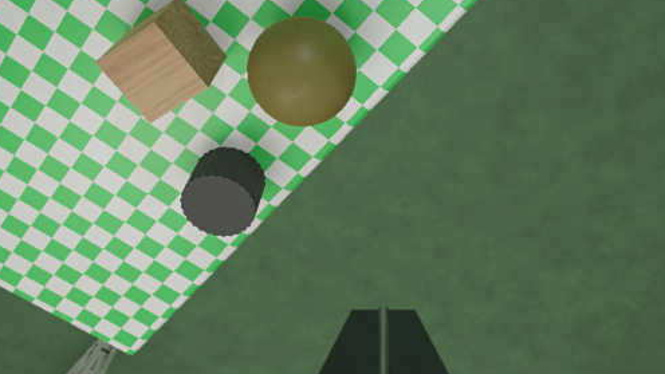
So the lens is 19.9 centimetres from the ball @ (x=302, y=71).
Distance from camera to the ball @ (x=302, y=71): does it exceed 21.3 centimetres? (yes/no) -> no
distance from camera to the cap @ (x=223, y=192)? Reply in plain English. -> 24.7 centimetres.
